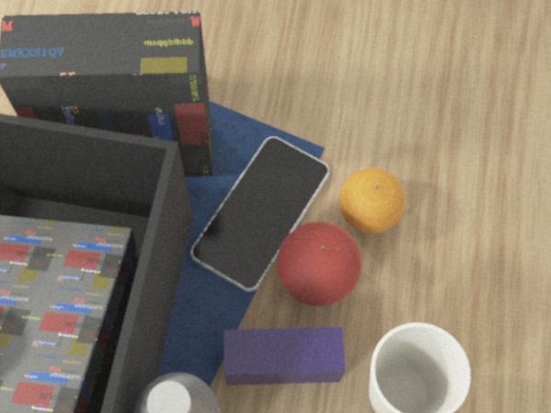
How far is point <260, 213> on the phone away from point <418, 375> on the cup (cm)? ~22.1 cm
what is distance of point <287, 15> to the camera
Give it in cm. ~91.3 cm
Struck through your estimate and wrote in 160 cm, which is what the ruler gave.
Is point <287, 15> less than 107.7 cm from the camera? no
